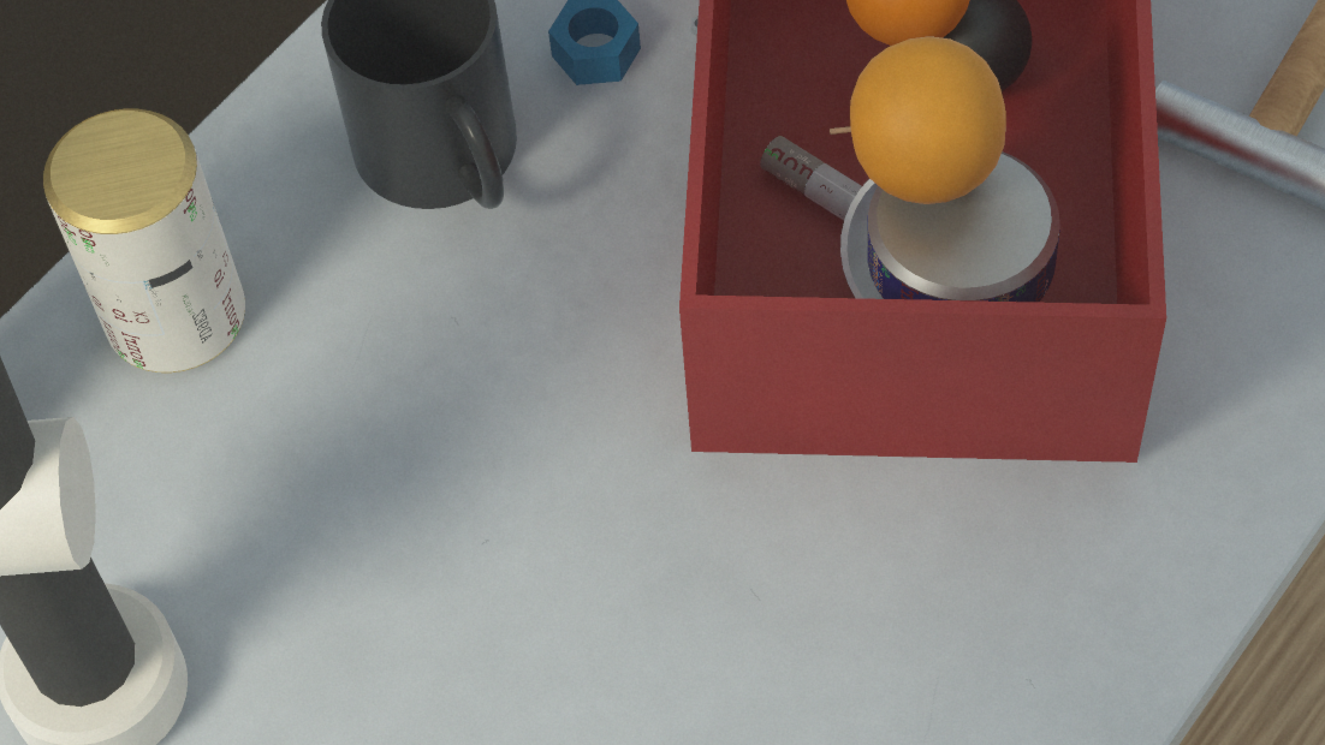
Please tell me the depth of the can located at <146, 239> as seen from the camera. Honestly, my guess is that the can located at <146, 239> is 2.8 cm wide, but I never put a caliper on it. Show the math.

Physical size ~ 6.4 cm
Edge pixels: (78, 270), (215, 211)
Apparent size = sqrt((215 - 78)**2 + (270 - 211)**2) = 149 px
Focal length ~ 2650 px
Depth = focal length * physical size / apparent size = 2650 * 6.4 / 149 = 113.8 cm
